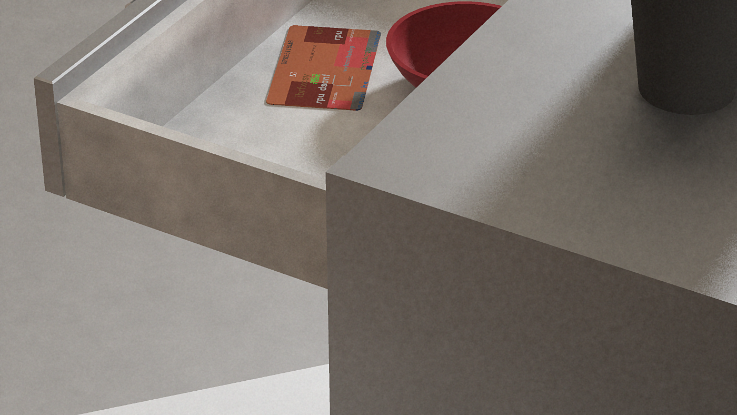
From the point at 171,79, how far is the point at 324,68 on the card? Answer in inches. 3.9in
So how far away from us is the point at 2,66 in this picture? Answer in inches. 134.1in
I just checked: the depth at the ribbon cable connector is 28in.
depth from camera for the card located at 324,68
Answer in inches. 52.3in
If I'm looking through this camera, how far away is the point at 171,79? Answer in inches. 50.2in
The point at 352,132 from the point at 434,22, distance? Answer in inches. 3.8in
